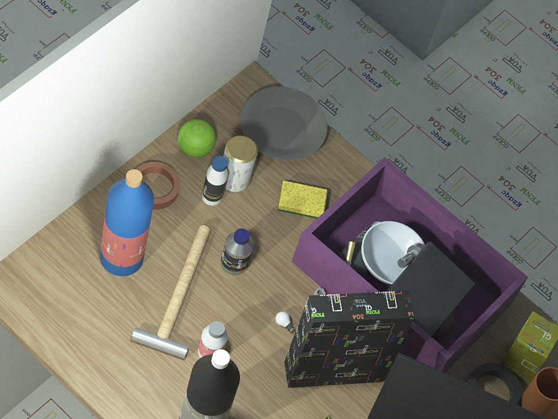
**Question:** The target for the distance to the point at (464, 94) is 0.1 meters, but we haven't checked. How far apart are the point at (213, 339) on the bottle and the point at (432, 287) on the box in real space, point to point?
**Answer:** 0.5 meters

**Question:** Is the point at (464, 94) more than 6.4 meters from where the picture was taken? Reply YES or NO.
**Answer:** NO

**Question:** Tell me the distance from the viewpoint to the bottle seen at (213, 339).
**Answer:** 3.1 meters

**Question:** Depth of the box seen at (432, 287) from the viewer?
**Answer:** 3.3 meters

